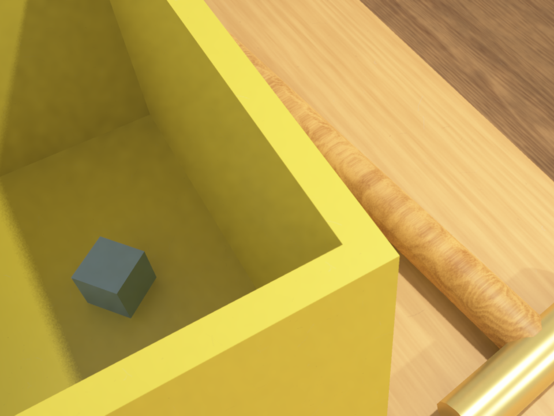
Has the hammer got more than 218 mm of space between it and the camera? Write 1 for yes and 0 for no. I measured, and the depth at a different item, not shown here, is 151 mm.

1

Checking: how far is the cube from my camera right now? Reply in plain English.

Relative to the camera, the cube sits at a depth of 342 mm.

